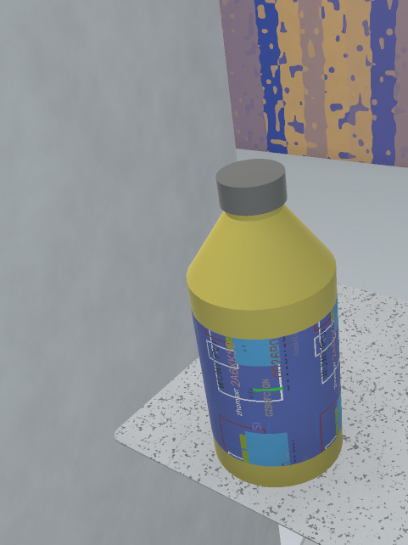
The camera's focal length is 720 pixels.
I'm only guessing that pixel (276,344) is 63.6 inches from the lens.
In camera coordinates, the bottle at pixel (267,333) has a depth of 12.3 inches.
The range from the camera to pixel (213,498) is 39.8 inches.
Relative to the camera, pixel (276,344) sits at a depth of 12.4 inches.
